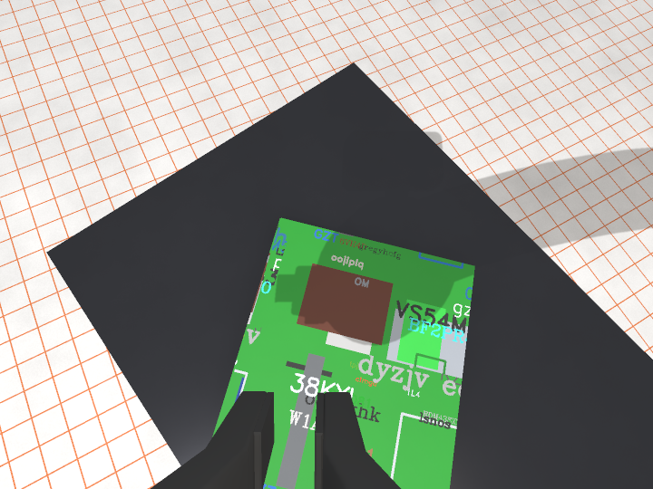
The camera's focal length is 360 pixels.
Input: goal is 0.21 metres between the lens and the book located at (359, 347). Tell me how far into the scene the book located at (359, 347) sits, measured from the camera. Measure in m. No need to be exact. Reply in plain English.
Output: The book located at (359, 347) sits about 0.22 metres away.
